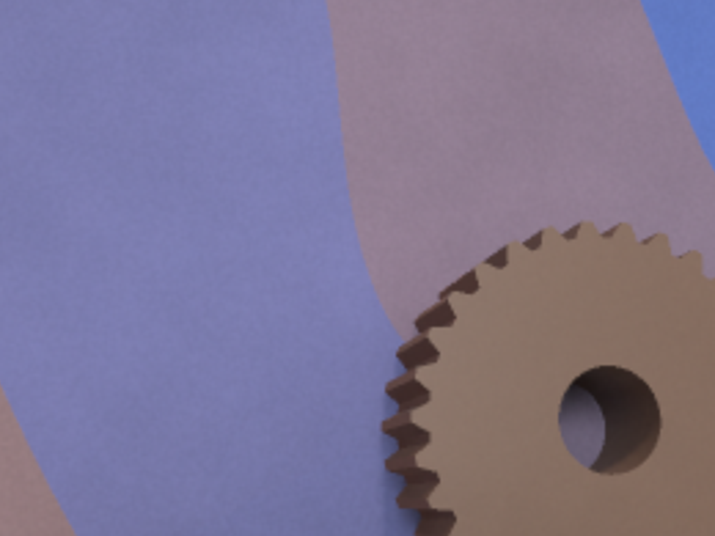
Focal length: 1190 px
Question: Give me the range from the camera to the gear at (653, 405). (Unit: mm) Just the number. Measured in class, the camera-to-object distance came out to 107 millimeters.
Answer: 107

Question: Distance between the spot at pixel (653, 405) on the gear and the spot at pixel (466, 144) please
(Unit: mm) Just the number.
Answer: 33

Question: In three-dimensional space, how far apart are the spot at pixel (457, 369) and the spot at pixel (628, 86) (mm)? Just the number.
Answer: 42

